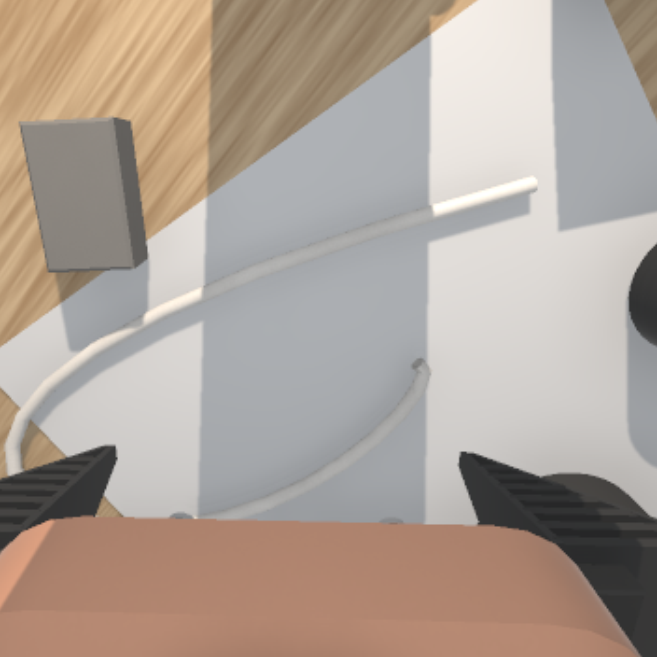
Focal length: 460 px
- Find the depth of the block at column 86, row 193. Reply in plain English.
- Seen from the camera, the block at column 86, row 193 lies at a depth of 154 mm.
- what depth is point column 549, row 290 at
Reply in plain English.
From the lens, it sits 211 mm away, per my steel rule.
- The camera is separated from point column 549, row 290 by 211 mm.
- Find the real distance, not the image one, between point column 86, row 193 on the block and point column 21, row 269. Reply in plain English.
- A string stretched from point column 86, row 193 on the block to point column 21, row 269 would measure 60 mm.
